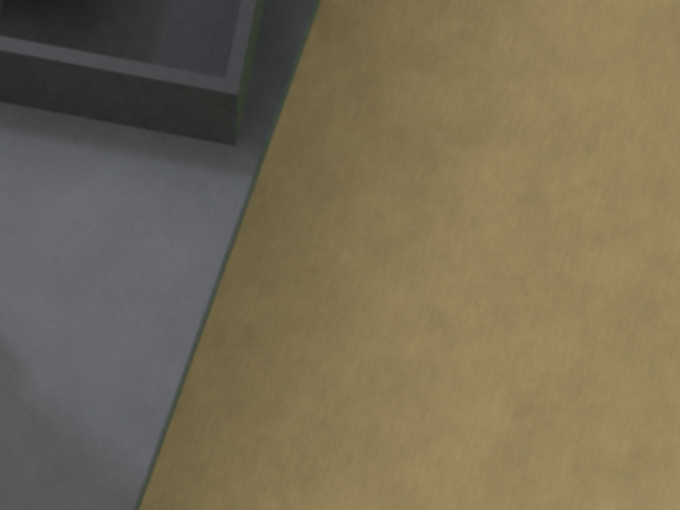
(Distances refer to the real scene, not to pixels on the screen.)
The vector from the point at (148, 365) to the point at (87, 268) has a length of 8 centimetres.
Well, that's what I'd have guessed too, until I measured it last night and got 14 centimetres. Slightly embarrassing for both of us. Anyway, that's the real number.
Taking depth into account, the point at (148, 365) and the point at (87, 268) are 14 centimetres apart.
